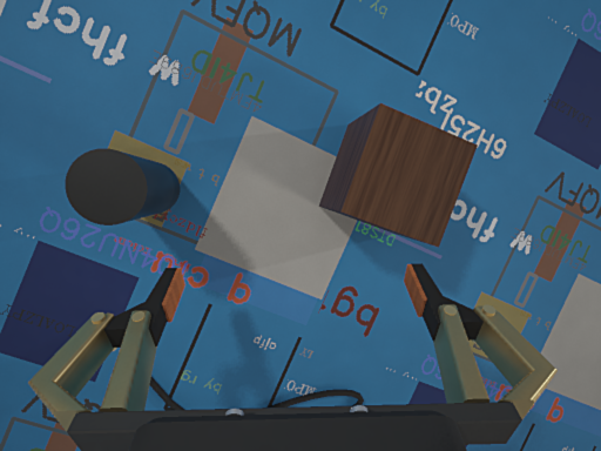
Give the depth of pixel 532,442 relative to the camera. 0.25 m from the camera.
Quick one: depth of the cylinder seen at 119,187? It's 0.131 m away.
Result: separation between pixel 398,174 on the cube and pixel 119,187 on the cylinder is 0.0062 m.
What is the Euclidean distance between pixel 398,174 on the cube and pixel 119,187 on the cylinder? It looks closer to 0.119 m, so I'd double-check that 0.0062 m.
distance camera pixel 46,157 Roughly 0.184 m from the viewpoint.
